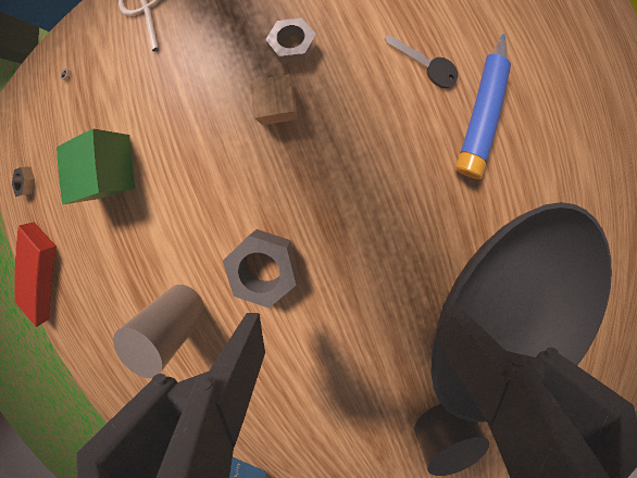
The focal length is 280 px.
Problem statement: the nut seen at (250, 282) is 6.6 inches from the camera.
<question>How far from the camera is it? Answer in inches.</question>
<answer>6.6</answer>
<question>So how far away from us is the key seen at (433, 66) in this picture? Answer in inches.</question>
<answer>5.7</answer>
